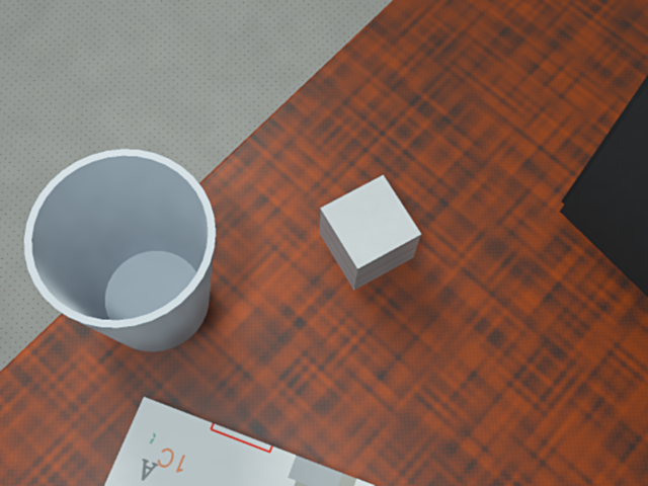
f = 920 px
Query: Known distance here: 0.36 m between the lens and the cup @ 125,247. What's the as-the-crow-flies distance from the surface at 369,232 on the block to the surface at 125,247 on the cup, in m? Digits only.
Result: 0.096
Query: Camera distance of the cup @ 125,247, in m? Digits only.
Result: 0.36
